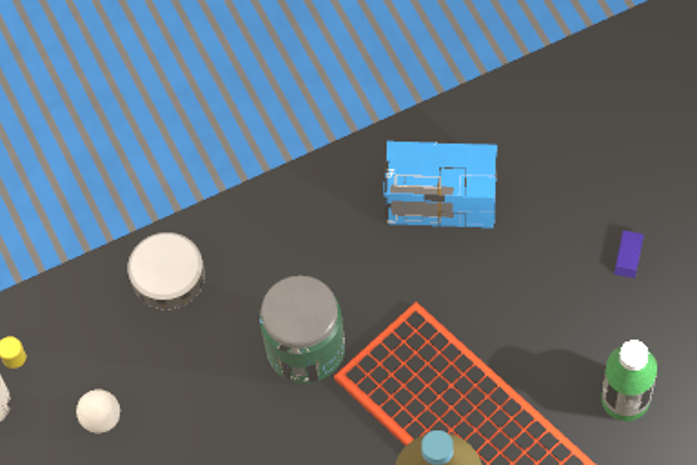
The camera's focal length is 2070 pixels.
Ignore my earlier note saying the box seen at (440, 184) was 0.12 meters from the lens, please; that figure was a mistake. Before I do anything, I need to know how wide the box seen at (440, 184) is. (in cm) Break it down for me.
Depth ≈ 233.8 cm
Opposite edges: (385, 182), (494, 186)
Span in the image = sqrt((494 - 385)^2 + (186 - 182)^2) = 109 px
True span = depth * span in the image / focal length = 233.8 * 109 / 2070 = 12.3 cm
